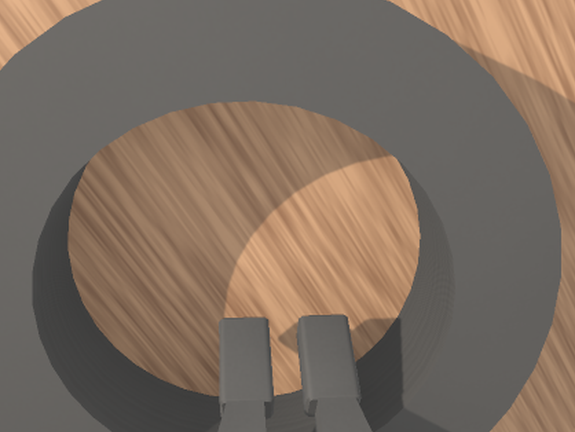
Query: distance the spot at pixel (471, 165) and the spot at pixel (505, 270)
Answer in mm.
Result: 21 millimetres.
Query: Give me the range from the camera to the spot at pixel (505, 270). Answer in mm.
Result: 109 millimetres.
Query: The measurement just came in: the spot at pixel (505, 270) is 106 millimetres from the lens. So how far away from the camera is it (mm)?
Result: 106 millimetres.
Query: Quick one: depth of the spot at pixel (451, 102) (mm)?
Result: 95 millimetres.
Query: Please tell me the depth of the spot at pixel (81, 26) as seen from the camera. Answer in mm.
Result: 87 millimetres.
